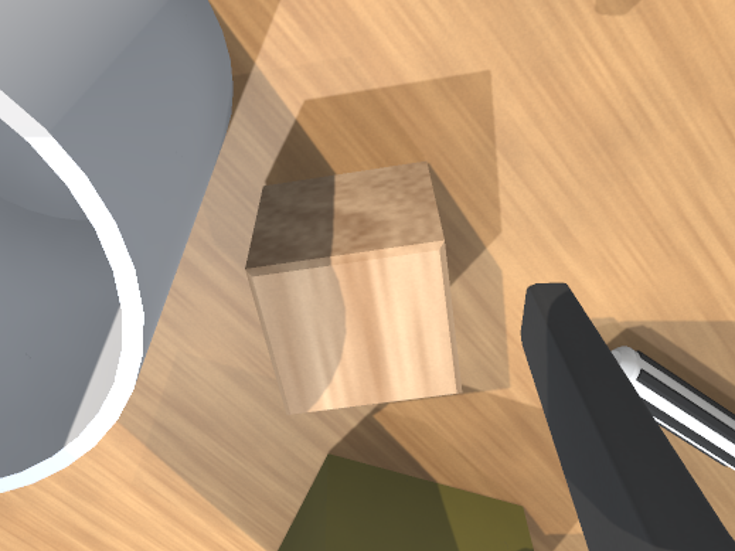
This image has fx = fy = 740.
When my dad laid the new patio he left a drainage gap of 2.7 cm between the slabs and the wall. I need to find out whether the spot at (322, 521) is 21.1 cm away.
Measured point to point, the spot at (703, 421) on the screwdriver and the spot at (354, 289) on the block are 13 cm apart.
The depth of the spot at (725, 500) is 27.1 cm.
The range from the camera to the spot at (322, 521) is 23.4 cm.
